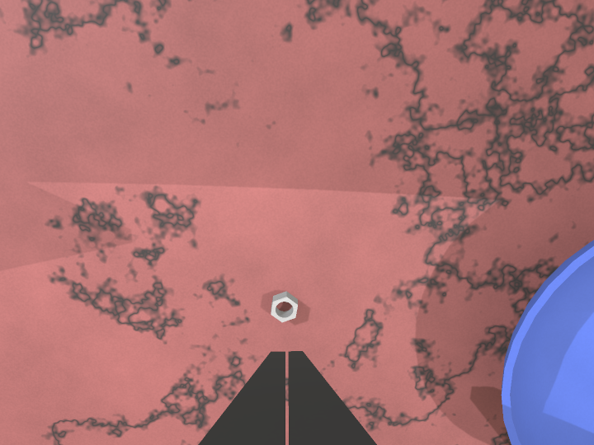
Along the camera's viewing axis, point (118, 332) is 7.6 inches out.
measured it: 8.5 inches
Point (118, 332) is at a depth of 8.5 inches.
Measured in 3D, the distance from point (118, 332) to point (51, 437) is 2.6 inches.
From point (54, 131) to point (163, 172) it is 1.7 inches.
